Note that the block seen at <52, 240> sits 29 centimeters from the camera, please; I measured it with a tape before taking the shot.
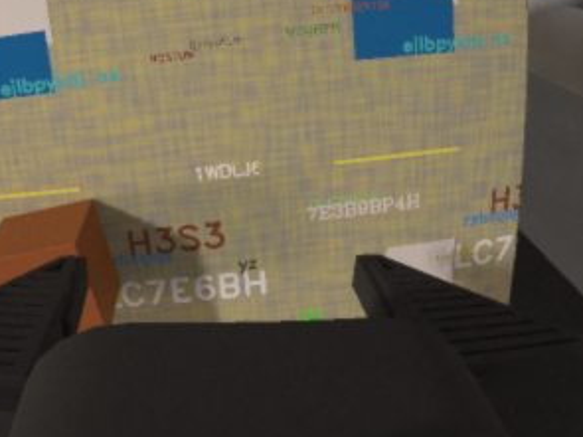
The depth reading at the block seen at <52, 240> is 29 centimeters.
